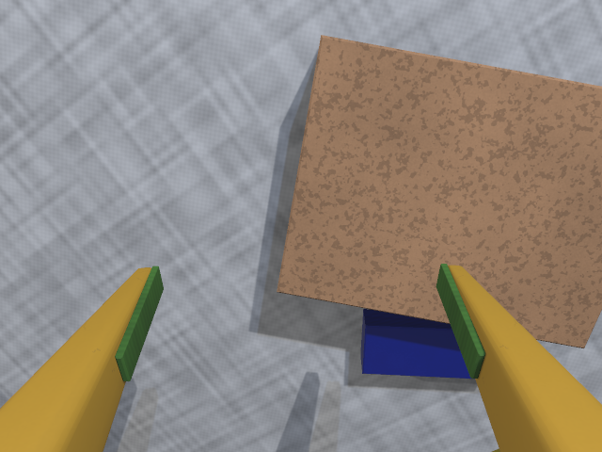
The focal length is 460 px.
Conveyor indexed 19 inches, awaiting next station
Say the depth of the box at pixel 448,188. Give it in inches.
6.9
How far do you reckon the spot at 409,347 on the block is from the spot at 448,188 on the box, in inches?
3.3
